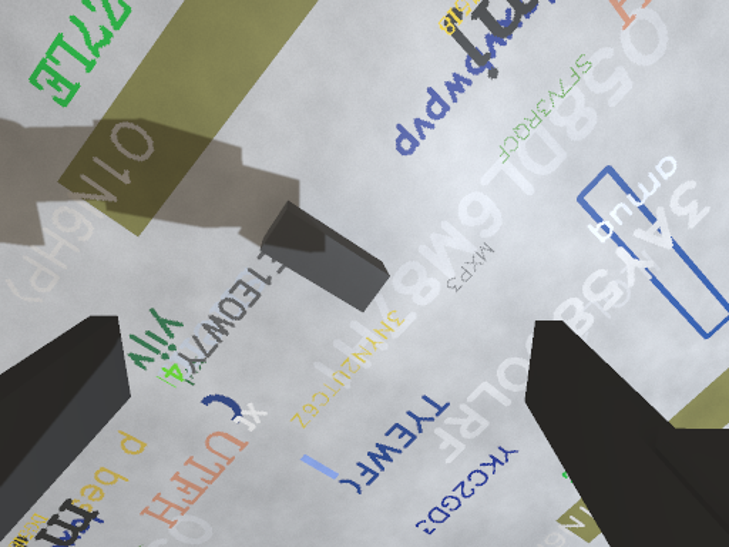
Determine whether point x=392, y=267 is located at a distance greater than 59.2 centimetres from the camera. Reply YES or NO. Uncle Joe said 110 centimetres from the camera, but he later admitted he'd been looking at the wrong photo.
NO
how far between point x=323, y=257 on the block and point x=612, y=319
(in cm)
18.7 centimetres
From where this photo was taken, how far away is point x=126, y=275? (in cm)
22.6 centimetres
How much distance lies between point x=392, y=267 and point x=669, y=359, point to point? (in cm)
19.9 centimetres
